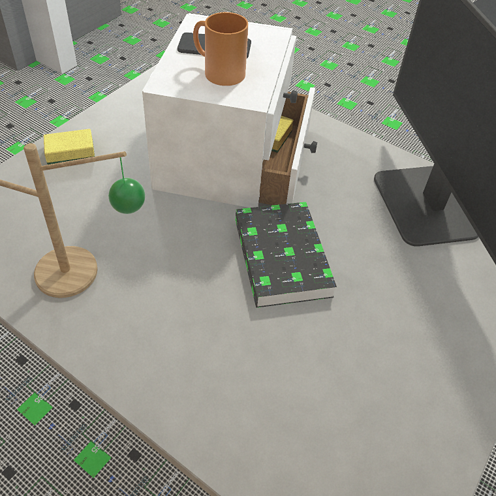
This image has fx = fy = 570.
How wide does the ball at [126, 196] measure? Around 2.2 inches
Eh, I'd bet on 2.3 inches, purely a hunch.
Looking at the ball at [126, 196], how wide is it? Around 2.2 inches
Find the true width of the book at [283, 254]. Around 6.1 inches
